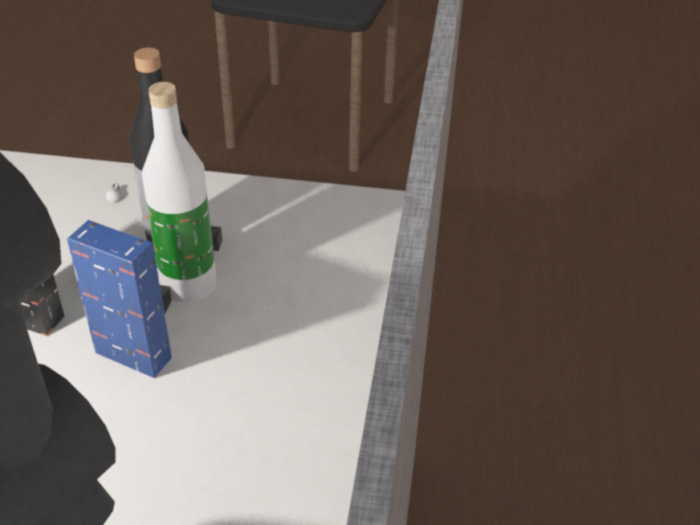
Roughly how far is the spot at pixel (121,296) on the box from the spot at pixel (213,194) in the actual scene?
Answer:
It comes to 38.3 cm.
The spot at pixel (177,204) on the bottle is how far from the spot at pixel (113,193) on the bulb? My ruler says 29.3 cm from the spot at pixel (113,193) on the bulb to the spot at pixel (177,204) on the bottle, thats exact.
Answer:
29.3 cm
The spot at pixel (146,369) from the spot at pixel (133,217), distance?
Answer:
31.7 cm
